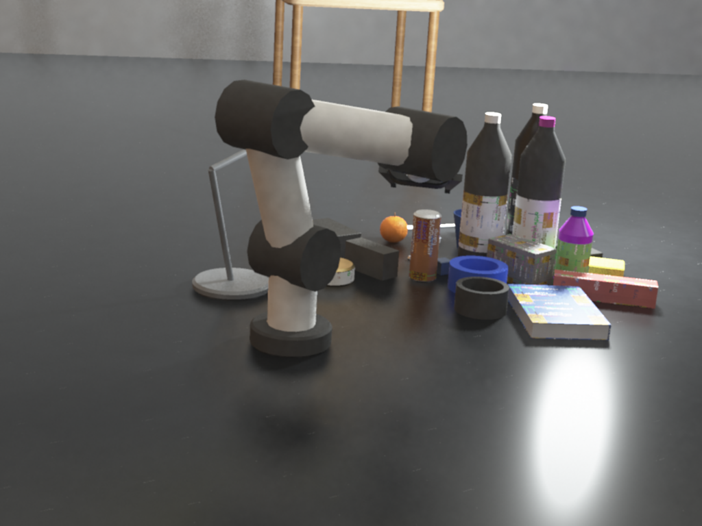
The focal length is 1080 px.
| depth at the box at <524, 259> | 2.1 m |
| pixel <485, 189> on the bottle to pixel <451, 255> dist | 0.2 m |
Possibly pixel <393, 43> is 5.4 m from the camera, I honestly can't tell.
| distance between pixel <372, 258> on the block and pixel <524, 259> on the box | 0.3 m |
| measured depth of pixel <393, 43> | 5.2 m |
